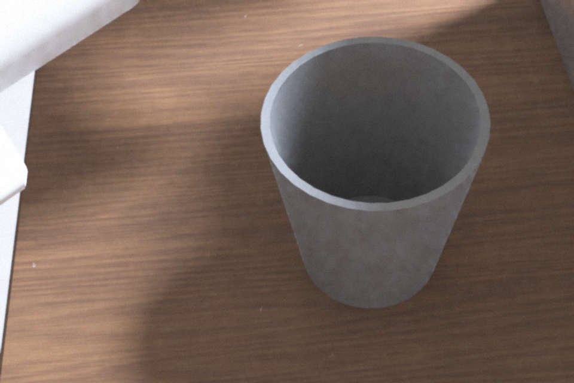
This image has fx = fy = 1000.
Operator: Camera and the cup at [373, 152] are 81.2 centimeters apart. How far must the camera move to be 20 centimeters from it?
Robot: 61.2 centimeters
